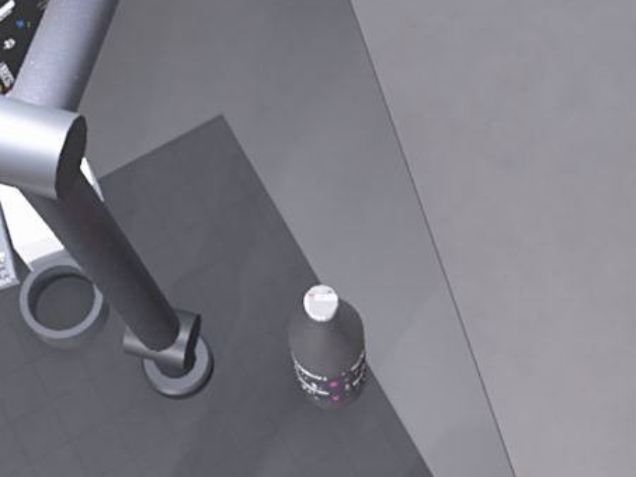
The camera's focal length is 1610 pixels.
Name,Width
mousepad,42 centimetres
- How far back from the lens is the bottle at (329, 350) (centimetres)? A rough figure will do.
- Approximately 157 centimetres
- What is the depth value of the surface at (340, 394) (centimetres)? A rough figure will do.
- Approximately 171 centimetres
